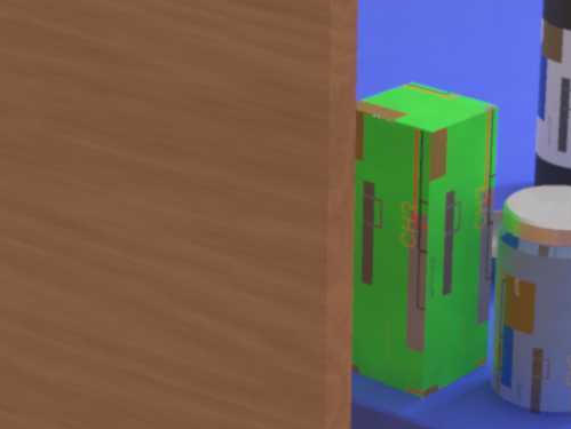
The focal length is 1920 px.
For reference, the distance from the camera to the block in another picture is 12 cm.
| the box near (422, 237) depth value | 121.8 cm |
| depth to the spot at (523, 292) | 120.6 cm |
